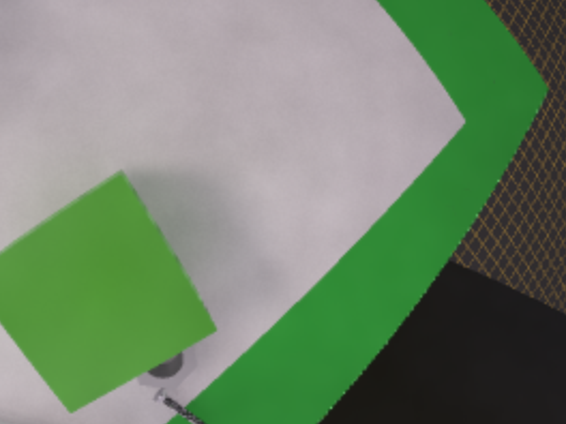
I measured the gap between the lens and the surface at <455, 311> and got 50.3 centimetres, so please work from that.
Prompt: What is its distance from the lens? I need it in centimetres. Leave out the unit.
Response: 50.3

